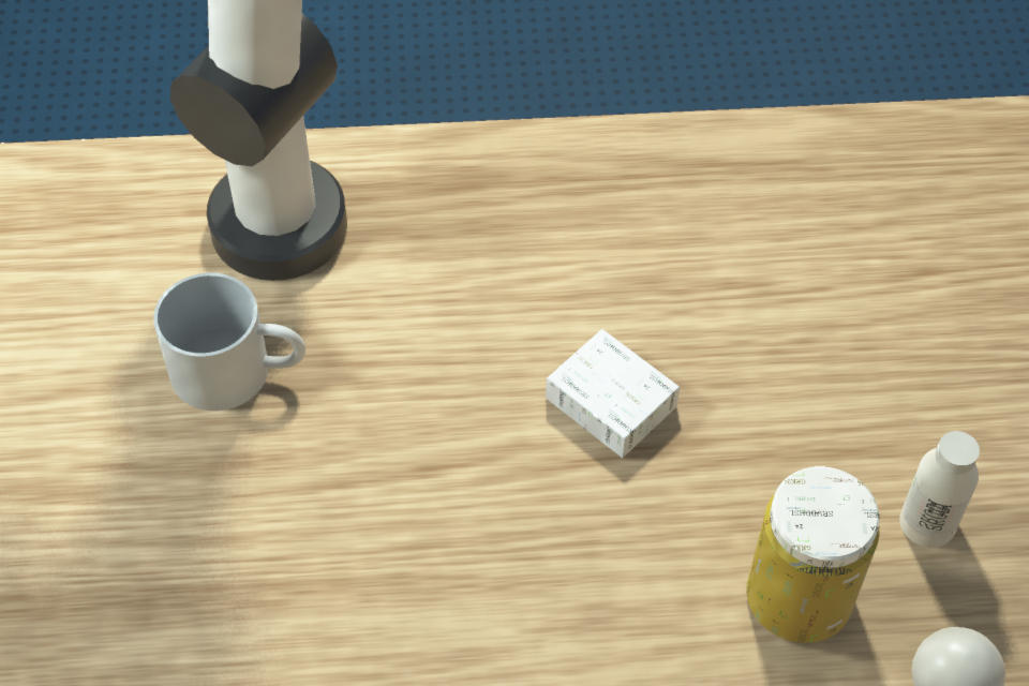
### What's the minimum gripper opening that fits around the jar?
That'd be about 8.1 centimetres.

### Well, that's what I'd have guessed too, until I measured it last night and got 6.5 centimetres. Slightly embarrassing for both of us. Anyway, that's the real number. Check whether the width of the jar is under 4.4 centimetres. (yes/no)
No.

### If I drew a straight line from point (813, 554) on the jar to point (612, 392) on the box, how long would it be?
21.2 centimetres

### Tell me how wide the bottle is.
3.5 centimetres wide.

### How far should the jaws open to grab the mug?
7.3 centimetres

